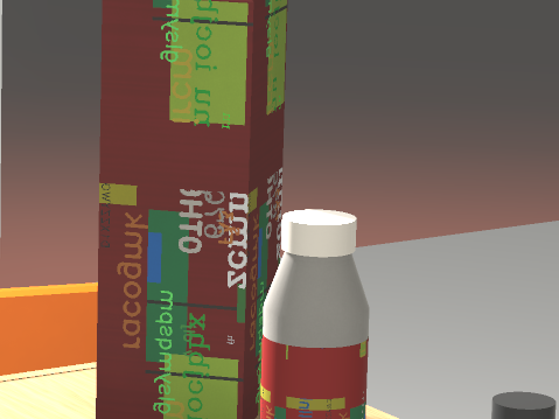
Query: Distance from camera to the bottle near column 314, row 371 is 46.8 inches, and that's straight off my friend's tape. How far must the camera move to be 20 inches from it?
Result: 26.8 inches
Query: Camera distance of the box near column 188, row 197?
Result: 51.5 inches
